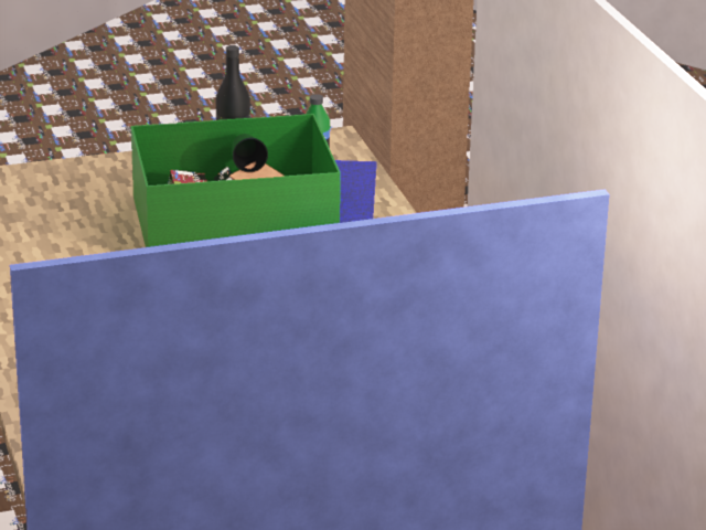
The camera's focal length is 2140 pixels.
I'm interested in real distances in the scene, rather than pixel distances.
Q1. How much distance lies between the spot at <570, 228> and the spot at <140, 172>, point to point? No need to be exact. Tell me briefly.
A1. Roughly 1.2 meters.

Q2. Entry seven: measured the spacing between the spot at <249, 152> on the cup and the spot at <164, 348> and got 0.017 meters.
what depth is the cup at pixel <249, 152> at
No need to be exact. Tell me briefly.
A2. Its depth is about 4.6 meters.

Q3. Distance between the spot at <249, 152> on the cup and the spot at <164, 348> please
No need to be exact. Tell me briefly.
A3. That 0.017 meters doesn't fit this picture. I'd estimate 1.2 meters.

